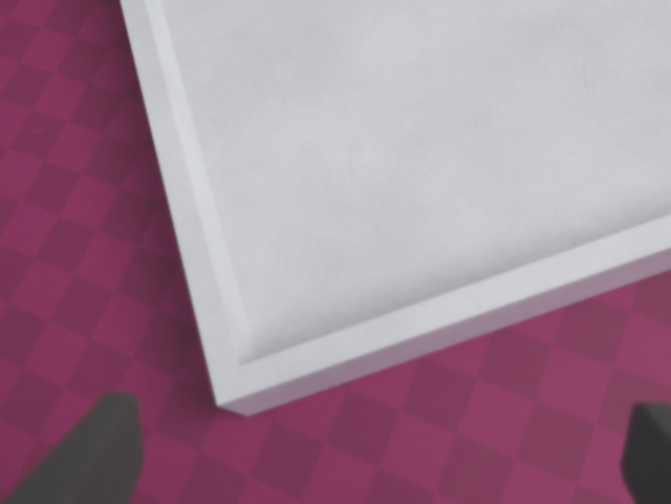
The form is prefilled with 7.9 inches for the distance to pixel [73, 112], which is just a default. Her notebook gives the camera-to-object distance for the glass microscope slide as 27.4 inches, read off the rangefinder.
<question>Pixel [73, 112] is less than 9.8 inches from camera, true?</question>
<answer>Yes.</answer>
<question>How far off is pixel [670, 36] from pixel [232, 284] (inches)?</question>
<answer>Around 5.1 inches.</answer>
